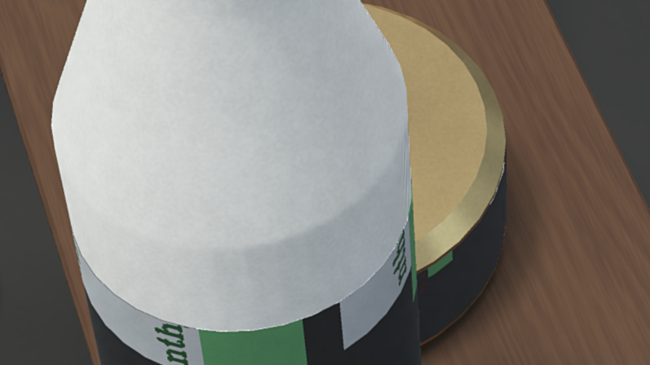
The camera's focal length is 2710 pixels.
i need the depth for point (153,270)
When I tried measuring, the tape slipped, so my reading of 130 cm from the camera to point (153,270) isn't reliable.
44.7 cm
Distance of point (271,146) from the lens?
42.9 cm
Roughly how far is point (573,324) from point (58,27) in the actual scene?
15.2 cm
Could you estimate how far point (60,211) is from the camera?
62.2 cm
